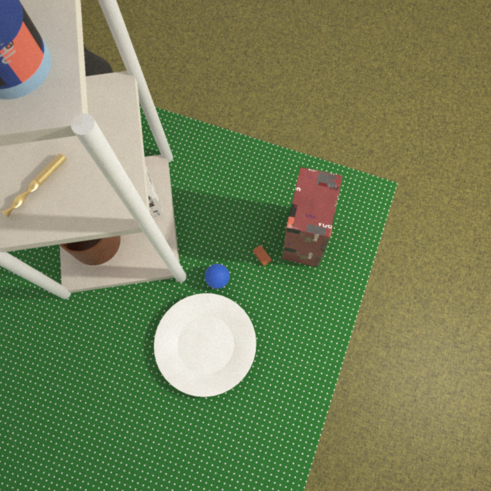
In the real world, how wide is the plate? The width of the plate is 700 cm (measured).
700 cm can't be right. It looks like about 17.1 cm.
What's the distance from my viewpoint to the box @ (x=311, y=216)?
It's 79.8 cm away.
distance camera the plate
It's about 92.2 cm away.
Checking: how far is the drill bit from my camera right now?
It's roughly 70.2 cm from the lens.
